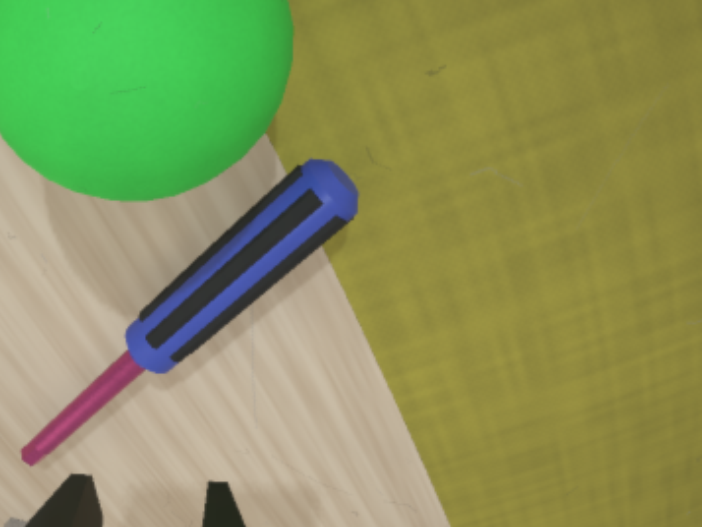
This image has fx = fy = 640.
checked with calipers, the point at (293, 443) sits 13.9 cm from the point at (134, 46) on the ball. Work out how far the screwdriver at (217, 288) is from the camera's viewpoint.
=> 14.3 cm.
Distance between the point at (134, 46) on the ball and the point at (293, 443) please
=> 13.9 cm.
